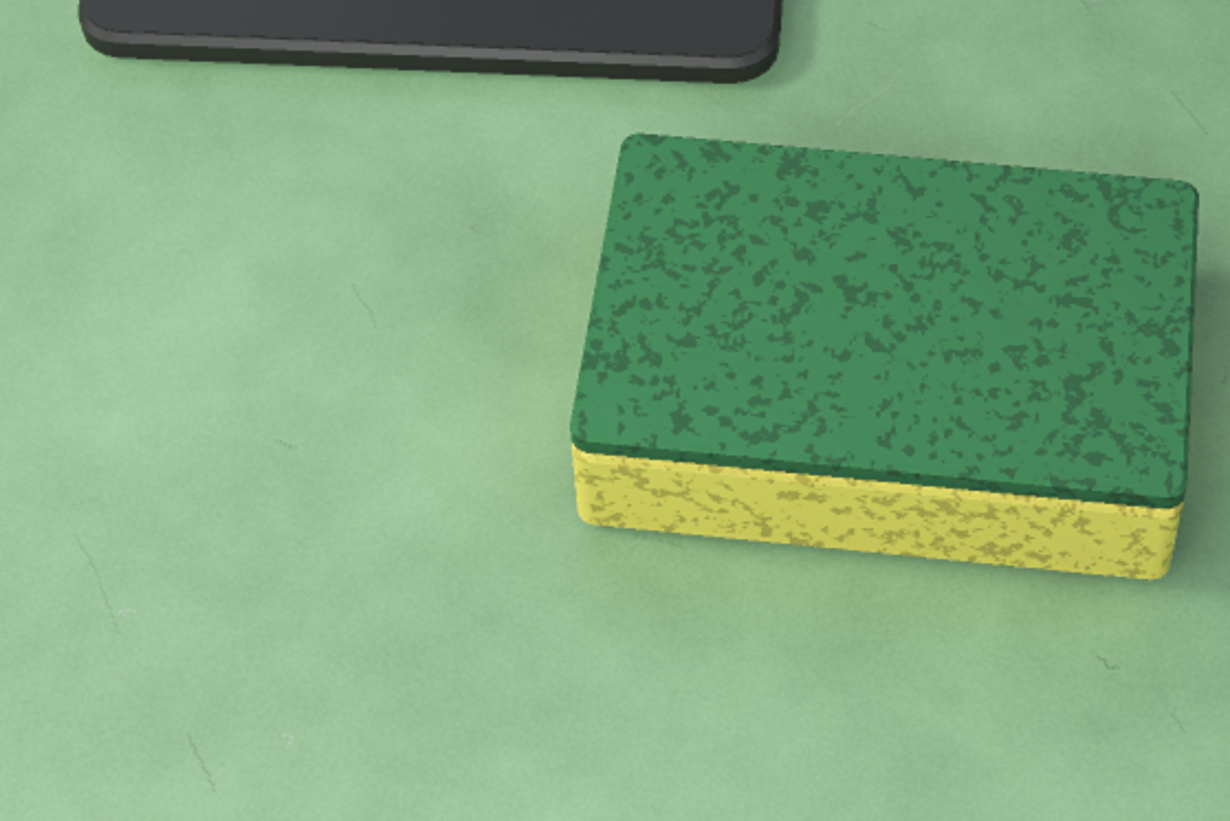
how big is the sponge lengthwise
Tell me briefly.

That's around 11.4 centimetres.

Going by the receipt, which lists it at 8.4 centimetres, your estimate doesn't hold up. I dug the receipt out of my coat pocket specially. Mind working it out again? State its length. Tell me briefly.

8.4 centimetres, as you mentioned.

